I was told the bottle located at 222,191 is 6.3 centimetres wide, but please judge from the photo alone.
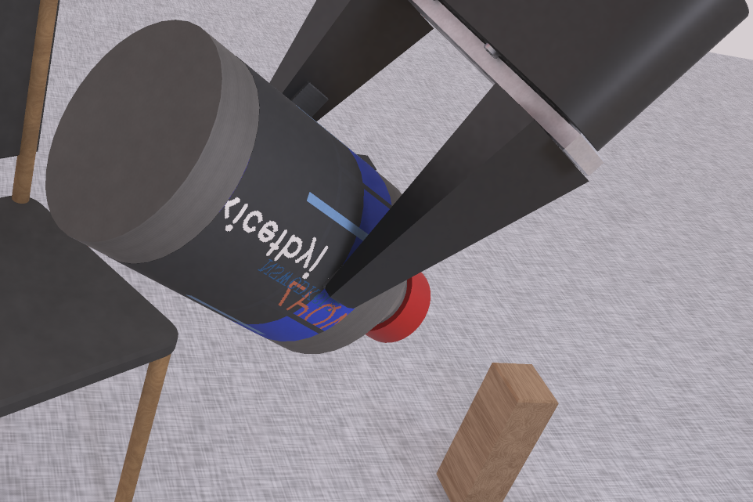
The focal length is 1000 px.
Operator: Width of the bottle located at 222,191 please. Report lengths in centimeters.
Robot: 6.2 cm
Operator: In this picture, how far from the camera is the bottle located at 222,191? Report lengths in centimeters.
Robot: 25.1 cm
